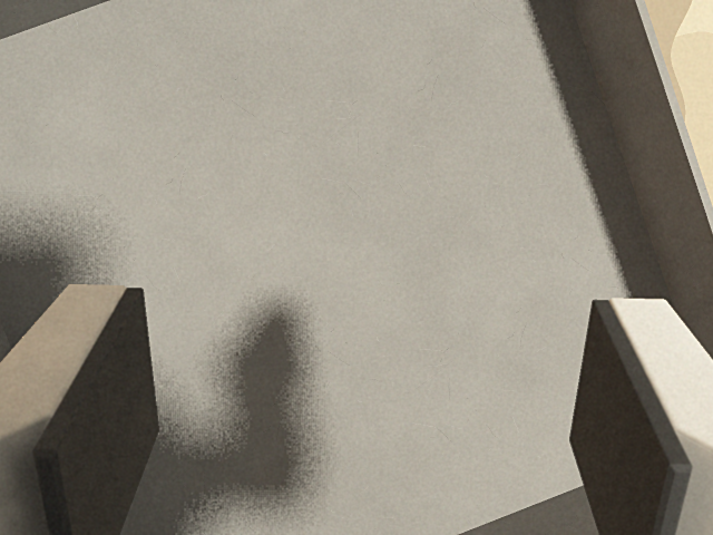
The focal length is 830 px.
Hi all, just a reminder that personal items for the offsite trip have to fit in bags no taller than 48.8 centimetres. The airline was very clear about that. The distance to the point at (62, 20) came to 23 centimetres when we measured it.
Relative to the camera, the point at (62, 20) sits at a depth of 23 centimetres.
